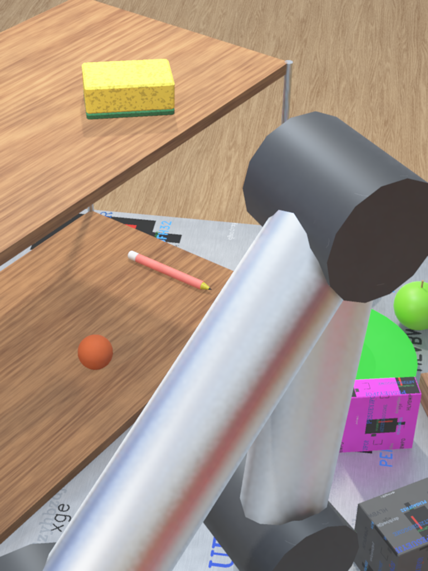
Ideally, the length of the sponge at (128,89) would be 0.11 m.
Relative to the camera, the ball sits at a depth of 1.236 m.
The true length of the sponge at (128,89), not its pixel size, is 0.087 m.
